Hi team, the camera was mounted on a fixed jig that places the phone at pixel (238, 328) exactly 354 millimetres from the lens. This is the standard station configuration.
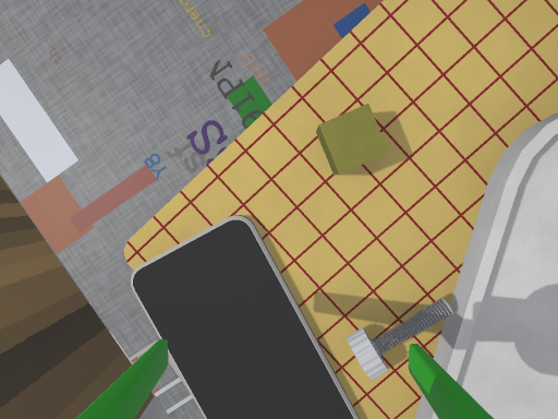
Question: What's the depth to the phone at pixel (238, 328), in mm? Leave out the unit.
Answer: 354

